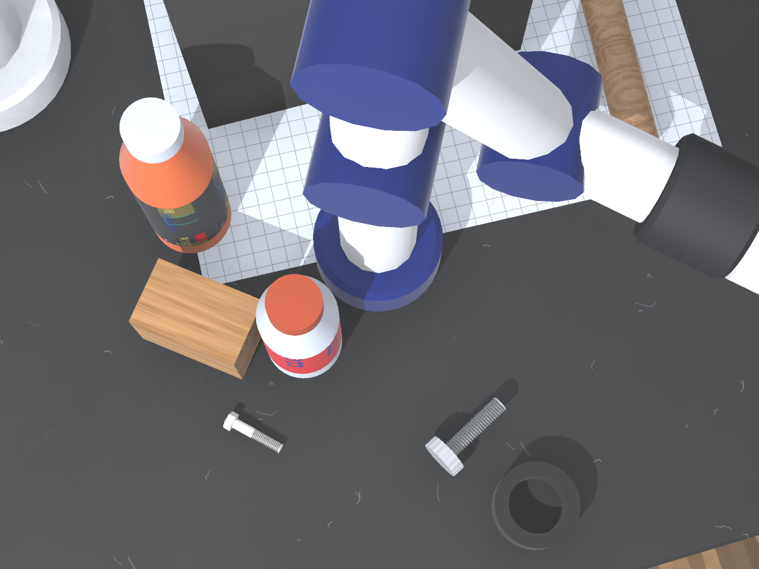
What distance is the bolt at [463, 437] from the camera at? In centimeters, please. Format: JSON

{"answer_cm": 74.2}

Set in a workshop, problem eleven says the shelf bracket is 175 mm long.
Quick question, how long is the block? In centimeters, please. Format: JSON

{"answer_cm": 7.3}

